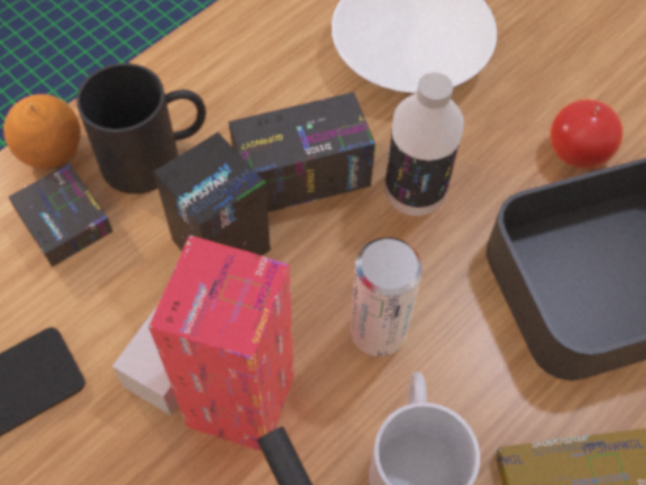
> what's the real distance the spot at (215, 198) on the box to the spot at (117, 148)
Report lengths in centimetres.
13.7 centimetres.
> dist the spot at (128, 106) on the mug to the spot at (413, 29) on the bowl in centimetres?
33.8 centimetres.
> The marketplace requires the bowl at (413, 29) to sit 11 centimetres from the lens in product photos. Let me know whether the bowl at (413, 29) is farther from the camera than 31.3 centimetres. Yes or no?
Yes.
